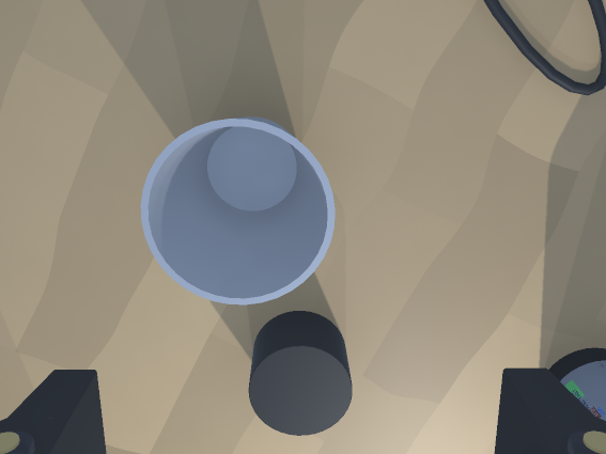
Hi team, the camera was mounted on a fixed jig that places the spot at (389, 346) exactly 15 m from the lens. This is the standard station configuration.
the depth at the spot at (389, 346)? I think there's been a mix-up: it looks like 14.6 inches, not 15 m.
